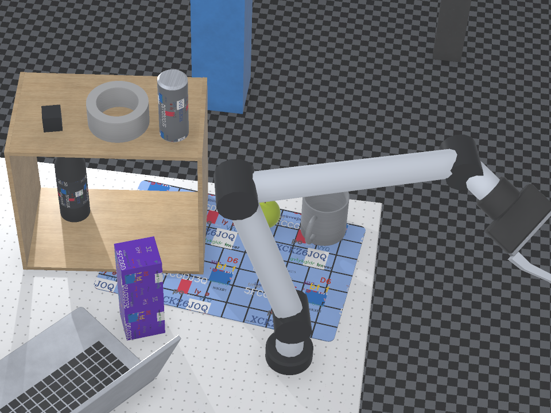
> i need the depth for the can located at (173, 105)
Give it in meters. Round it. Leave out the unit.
2.4
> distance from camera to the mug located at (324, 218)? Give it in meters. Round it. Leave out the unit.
2.6
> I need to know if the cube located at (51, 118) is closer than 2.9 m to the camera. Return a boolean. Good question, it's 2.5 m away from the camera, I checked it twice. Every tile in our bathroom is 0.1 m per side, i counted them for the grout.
True.
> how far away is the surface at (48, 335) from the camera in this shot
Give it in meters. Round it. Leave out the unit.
2.6
